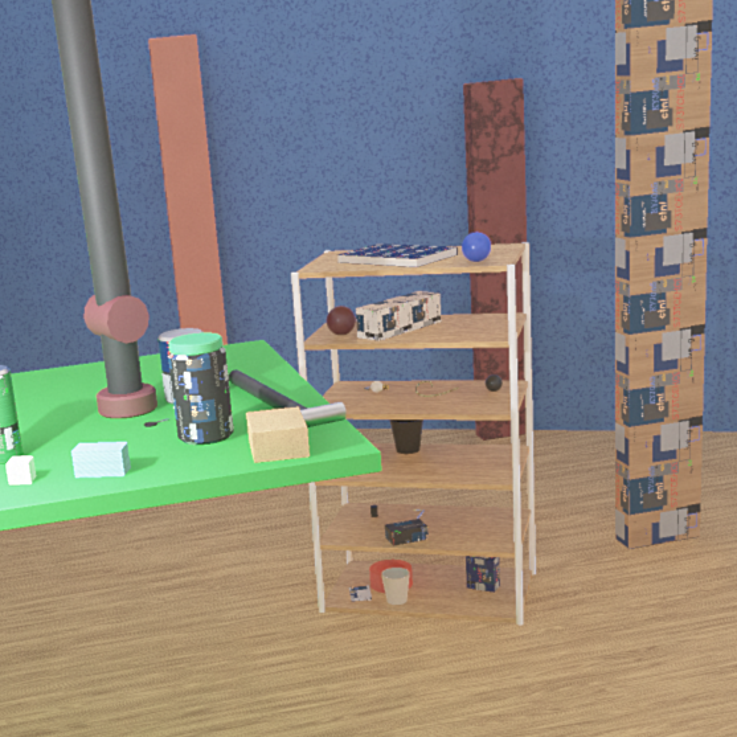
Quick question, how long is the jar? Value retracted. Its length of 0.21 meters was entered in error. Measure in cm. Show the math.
Depth ≈ 169.4 cm
Endpoints: (194, 333), (207, 444)
Span in the image = √((207 - 194)² + (444 - 333)²) = 112 px
Focal length ≈ 1200 px
True span = depth · span in the image / focal length = 169.4 · 112 / 1200 = 15.8 cm
